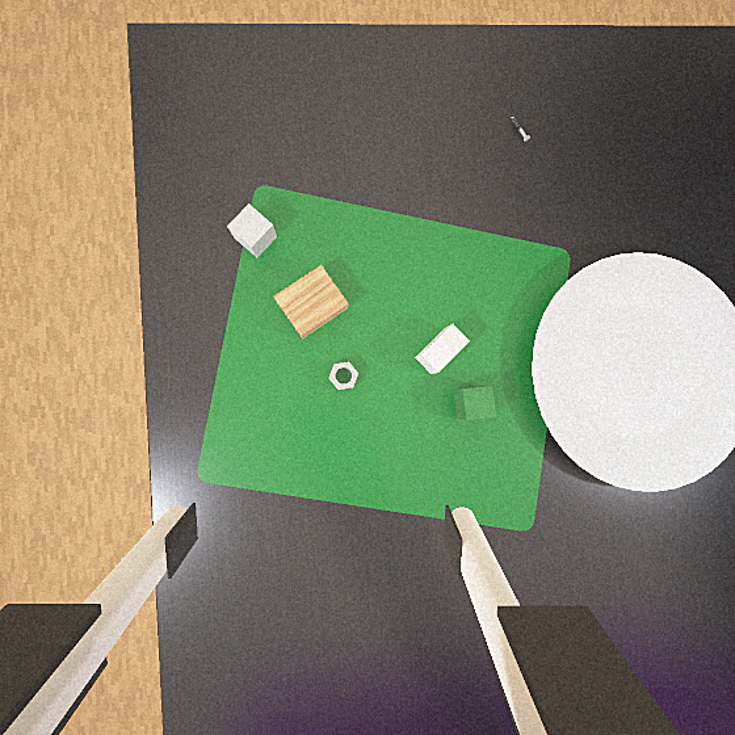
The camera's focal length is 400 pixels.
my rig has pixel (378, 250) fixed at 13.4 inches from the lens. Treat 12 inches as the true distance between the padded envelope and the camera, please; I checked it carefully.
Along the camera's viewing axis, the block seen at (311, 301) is 12.3 inches out.
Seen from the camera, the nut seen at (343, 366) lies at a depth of 12.6 inches.
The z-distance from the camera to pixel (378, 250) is 13.4 inches.
